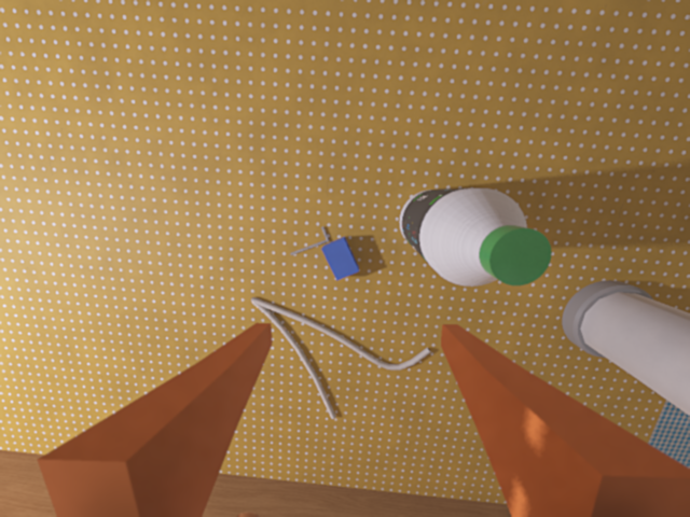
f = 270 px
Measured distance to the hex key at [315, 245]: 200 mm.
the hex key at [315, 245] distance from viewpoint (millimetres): 200
